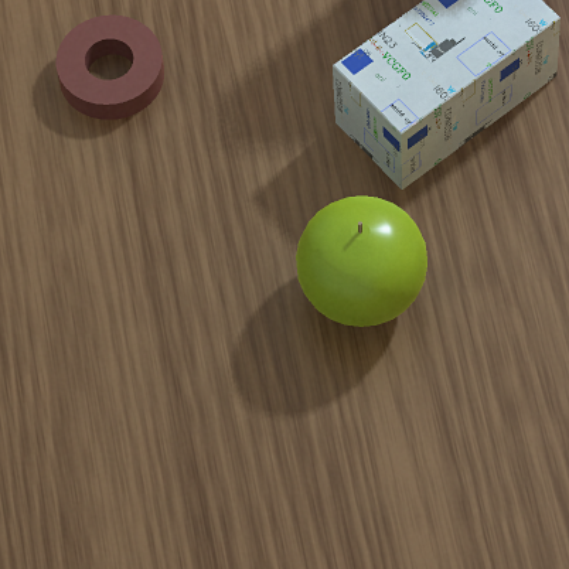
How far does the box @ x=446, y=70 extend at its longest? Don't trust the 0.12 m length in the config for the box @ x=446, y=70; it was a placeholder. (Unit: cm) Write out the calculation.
Distance ≈ 195.1 cm
Endpoints: (353, 138), (539, 0)
Apparent size = √((539 - 353)² + (138 - 0)²) = 232 px
Focal length ≈ 3050 px
Physical size = distance × apparent size / focal length = 195.1 × 232 / 3050 = 14.8 cm
